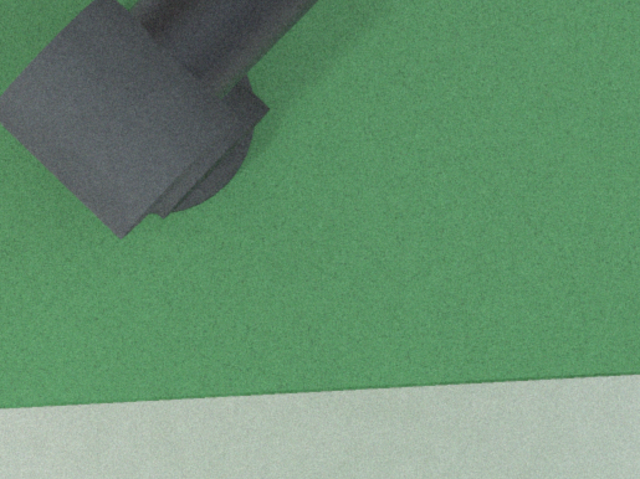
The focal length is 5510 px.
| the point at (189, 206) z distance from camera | 4 m |
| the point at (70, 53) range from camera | 3.5 m |
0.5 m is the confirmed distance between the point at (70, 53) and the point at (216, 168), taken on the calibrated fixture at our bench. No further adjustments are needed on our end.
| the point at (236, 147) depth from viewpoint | 4 m |
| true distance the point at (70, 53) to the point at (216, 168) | 0.5 m |
